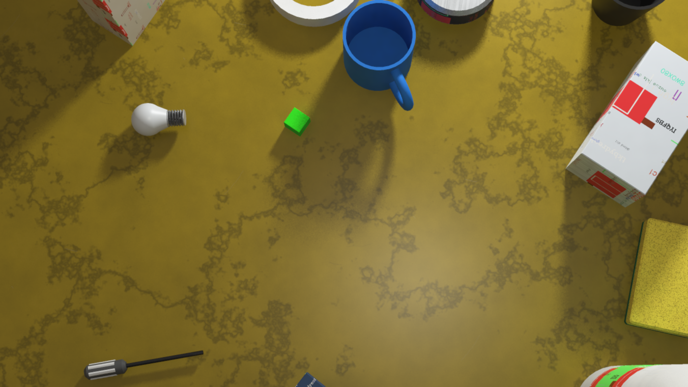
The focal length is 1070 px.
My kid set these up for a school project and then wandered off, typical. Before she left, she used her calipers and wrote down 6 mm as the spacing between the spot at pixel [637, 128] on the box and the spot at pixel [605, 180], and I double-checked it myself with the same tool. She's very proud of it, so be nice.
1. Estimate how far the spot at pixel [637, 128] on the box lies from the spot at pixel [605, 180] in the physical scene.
Roughly 6 centimeters. The 6 mm figure must have the wrong number or unit.
